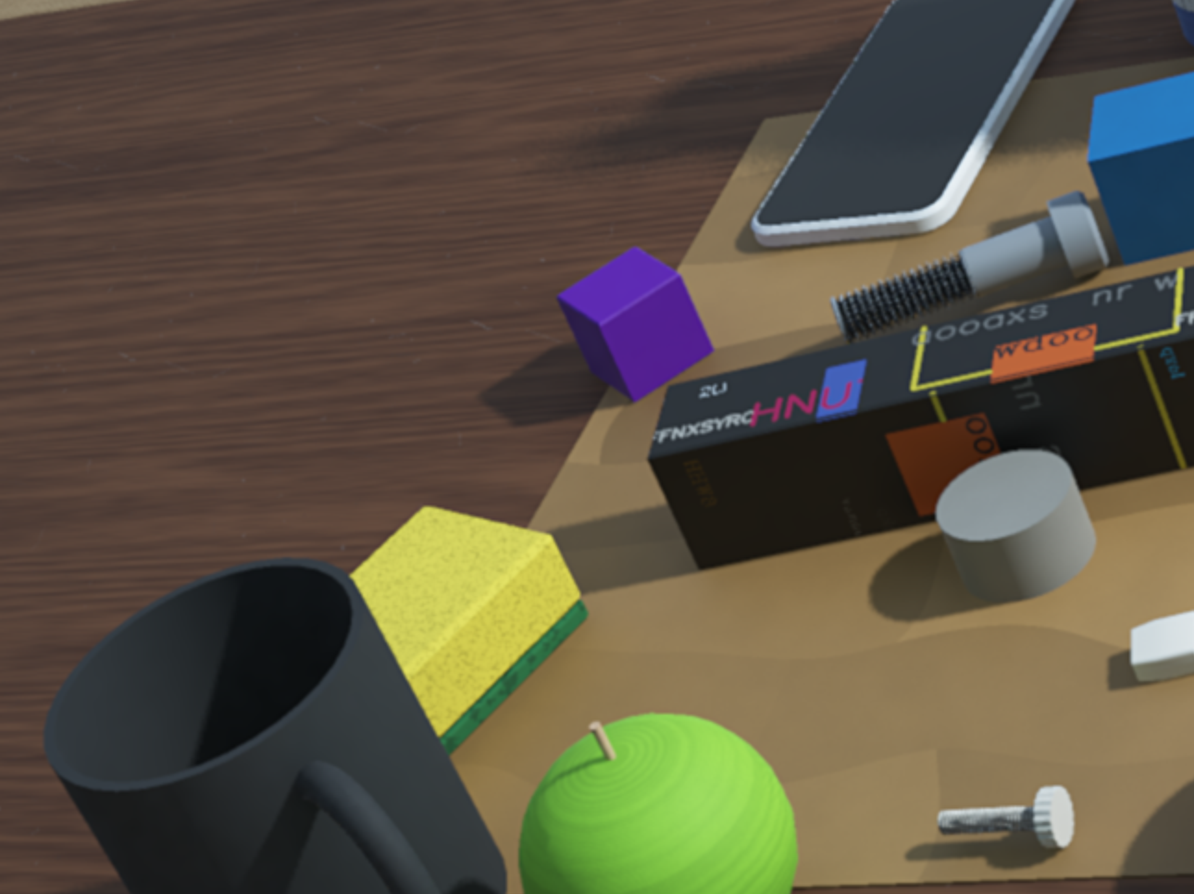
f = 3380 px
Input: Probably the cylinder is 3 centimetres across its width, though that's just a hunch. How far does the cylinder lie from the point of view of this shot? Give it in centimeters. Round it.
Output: 89 centimetres
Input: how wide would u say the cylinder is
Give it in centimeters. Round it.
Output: 4 centimetres
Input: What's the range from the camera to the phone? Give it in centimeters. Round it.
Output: 113 centimetres
